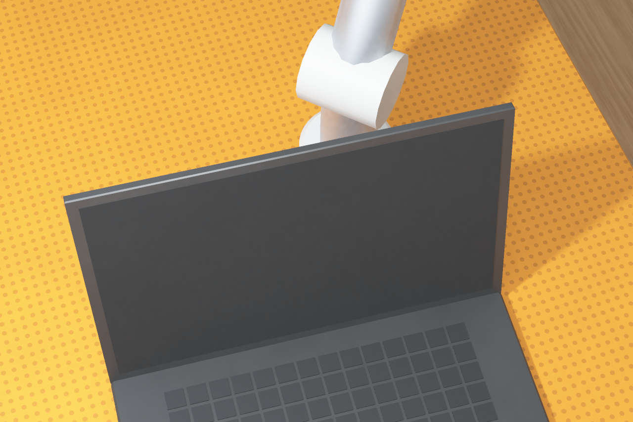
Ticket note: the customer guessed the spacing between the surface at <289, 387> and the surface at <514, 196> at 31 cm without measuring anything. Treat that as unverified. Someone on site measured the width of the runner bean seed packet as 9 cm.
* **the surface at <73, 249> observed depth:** 119 cm.
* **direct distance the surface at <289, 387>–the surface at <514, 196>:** 29 cm.
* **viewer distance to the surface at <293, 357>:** 112 cm.
